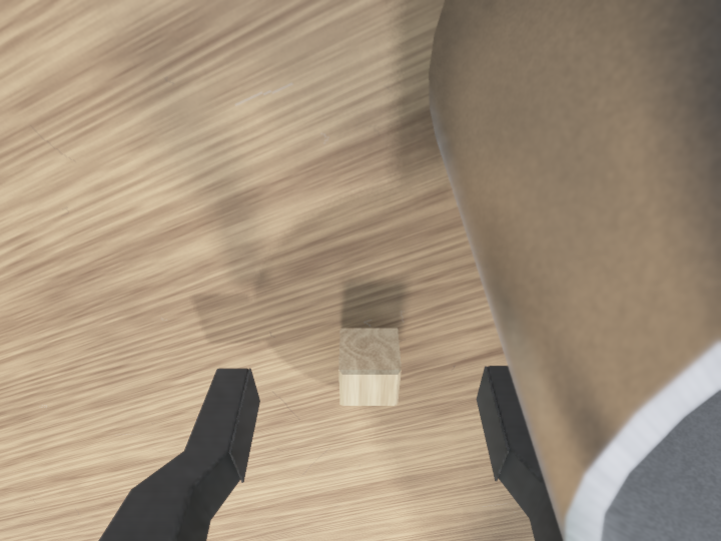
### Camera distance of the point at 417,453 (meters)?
0.215 meters

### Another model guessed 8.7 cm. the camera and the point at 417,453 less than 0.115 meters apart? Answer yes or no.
no

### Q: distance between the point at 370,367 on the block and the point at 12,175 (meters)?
0.113 meters

